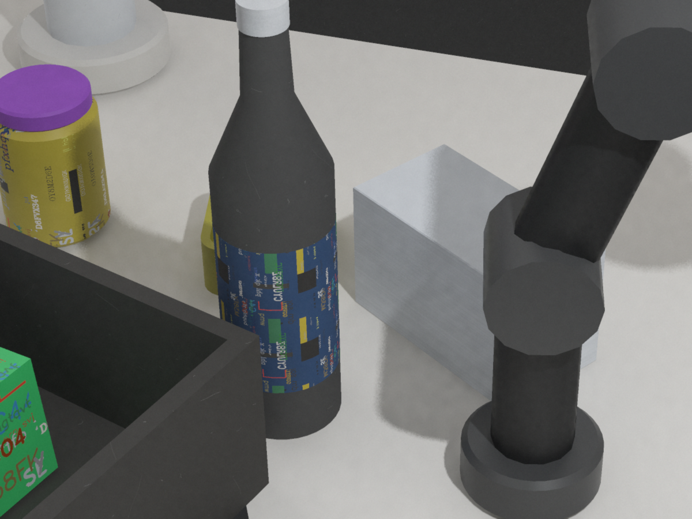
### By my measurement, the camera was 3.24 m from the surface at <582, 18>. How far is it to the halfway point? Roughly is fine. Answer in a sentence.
Going by the figure you gave, it's 1.62 m.

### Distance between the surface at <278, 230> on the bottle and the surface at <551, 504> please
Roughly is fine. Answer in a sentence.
It comes to 0.24 m.

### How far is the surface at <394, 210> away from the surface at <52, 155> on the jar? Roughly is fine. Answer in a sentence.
It comes to 0.27 m.

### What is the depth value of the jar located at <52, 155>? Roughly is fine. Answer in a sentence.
The camera is 1.28 m from the jar located at <52, 155>.

